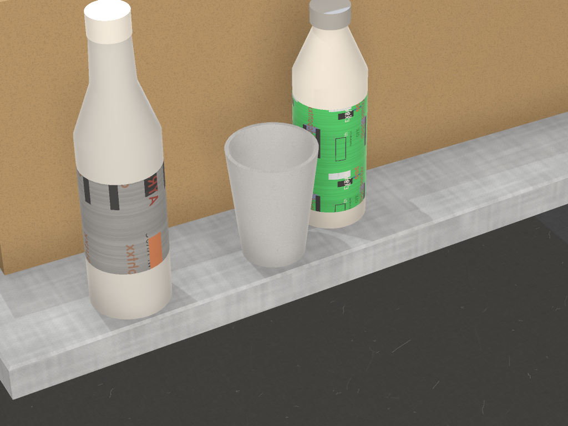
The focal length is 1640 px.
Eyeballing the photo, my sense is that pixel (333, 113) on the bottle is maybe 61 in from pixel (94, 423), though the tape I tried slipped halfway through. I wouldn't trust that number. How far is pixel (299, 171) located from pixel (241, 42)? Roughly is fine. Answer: Approximately 4 in.
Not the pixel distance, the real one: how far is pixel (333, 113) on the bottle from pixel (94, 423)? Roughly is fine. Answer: Roughly 45 in.
